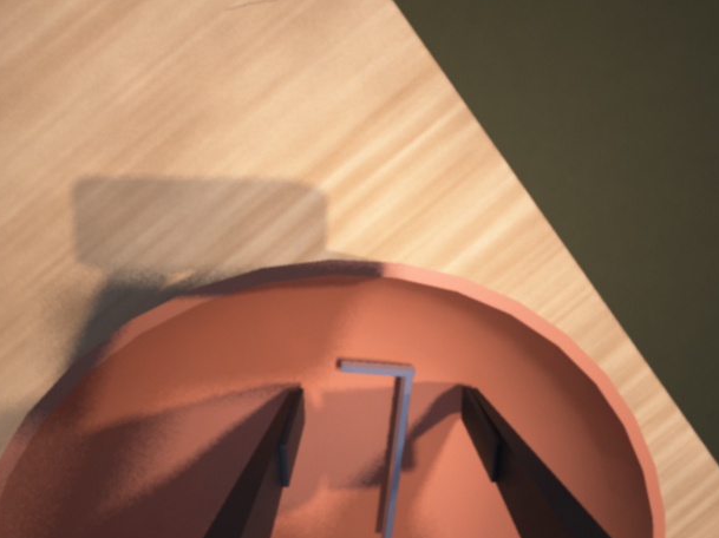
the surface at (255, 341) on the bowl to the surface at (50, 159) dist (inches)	3.1
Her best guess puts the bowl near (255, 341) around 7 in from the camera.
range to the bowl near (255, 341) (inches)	3.3
